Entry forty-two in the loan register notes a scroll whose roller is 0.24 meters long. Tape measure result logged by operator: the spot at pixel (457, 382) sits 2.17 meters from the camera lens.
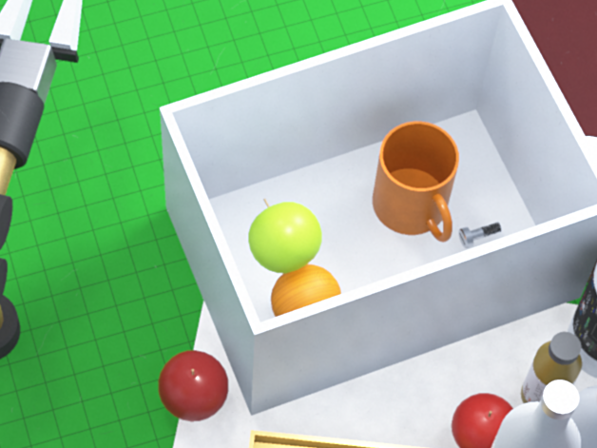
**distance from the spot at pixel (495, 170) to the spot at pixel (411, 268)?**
0.18 meters

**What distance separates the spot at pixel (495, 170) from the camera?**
2.3 meters

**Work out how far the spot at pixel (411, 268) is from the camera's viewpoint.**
2.23 meters

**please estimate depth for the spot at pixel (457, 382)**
2.17 meters

